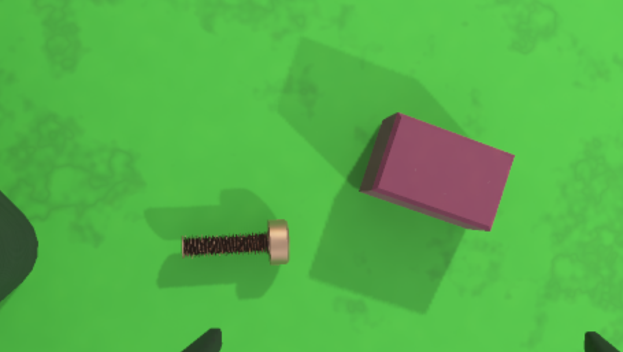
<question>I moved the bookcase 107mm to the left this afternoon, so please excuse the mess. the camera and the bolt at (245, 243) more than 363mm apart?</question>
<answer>no</answer>
